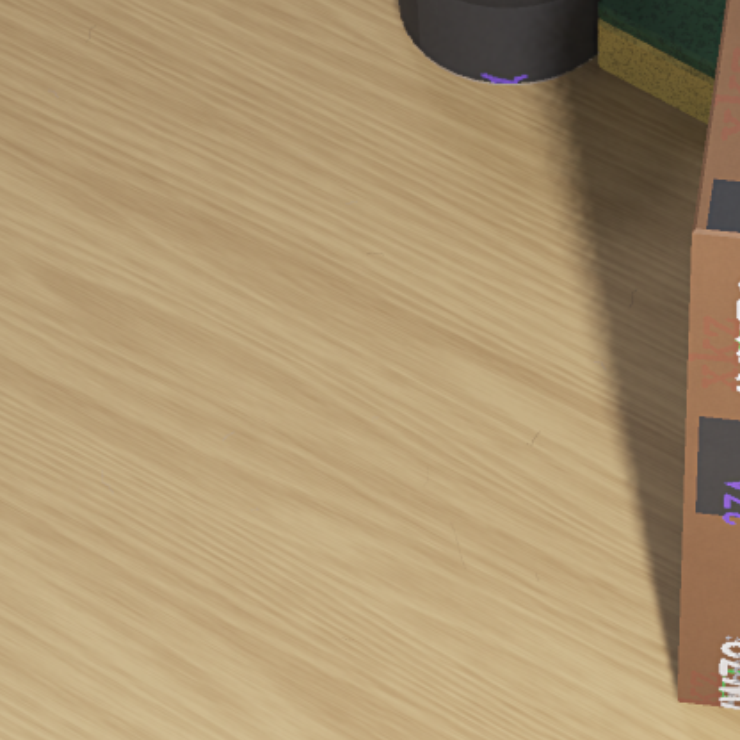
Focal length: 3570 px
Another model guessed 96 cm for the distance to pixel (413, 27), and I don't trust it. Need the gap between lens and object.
Roughly 102.8 cm
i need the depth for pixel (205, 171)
Roughly 101.7 cm
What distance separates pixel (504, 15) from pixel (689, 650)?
Roughly 21 cm
